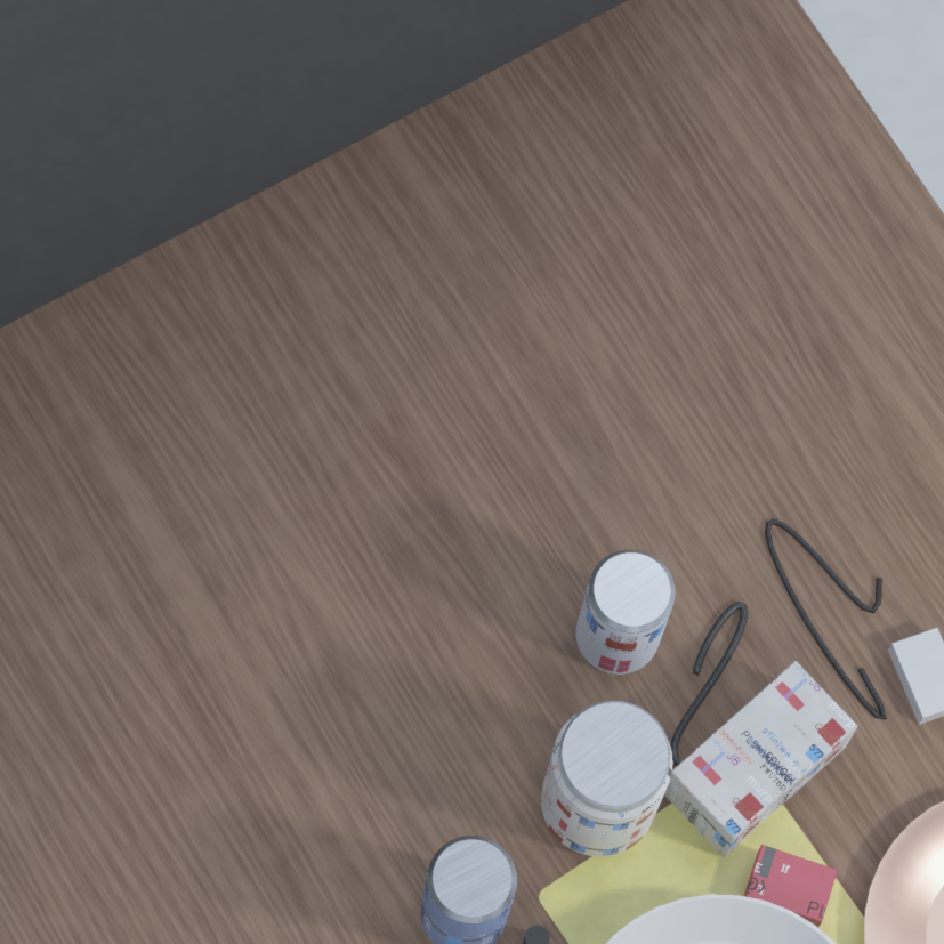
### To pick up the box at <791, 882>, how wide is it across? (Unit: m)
Approx. 0.04m

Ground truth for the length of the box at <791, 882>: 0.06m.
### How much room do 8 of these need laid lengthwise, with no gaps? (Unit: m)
0.48m

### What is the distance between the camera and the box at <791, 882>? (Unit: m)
Approx. 2.67m

